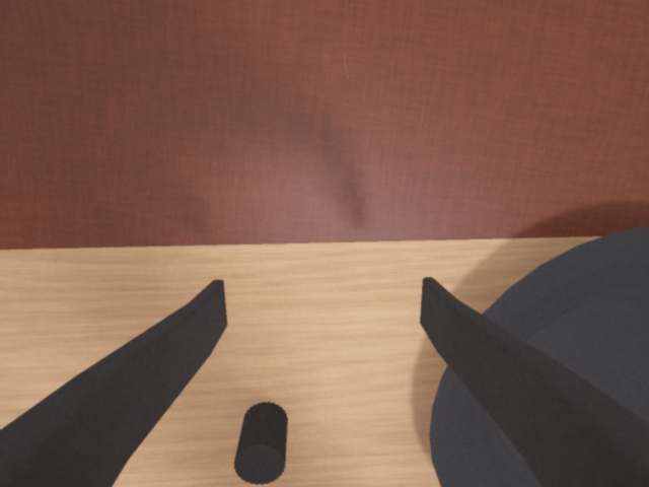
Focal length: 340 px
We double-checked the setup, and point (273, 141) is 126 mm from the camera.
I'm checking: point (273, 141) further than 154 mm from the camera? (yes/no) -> no
